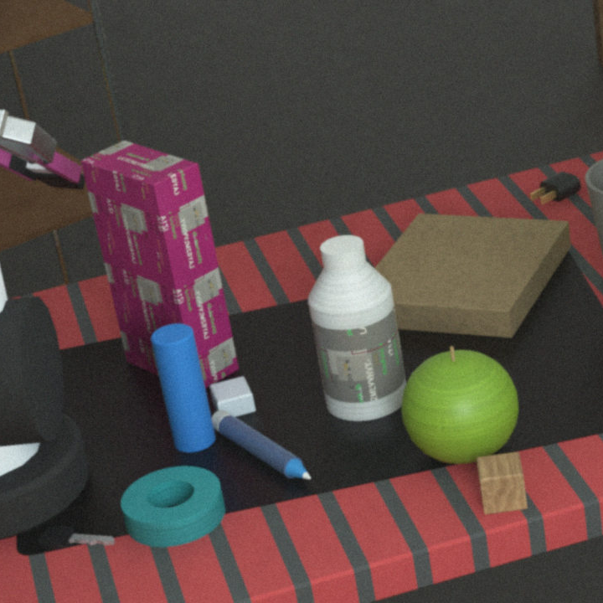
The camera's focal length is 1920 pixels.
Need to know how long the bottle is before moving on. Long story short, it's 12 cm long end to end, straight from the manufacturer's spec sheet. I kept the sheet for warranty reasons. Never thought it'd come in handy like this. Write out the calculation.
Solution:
Physical span ≈ 12.0 cm (as stated)
There's nothing to calculate: the length is 12.0 cm.
